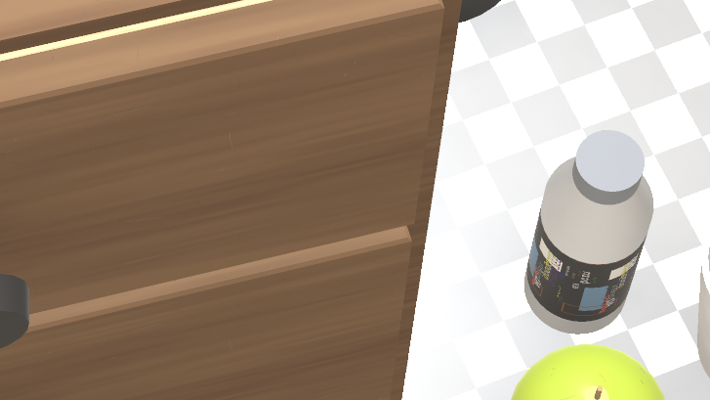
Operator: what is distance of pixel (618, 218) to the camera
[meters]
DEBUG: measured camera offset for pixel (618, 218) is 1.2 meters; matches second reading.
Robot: 1.2
